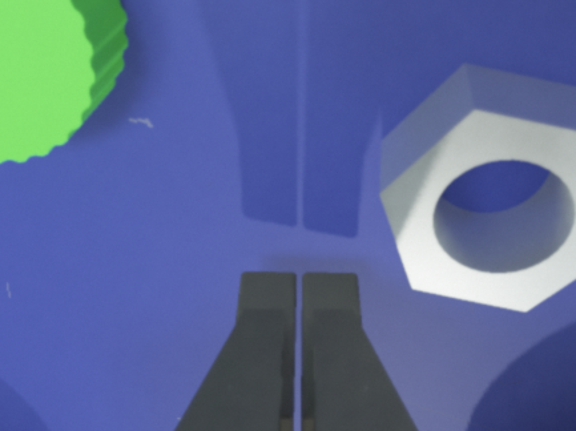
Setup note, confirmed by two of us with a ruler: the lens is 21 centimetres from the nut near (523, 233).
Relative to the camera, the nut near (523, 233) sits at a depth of 21 centimetres.
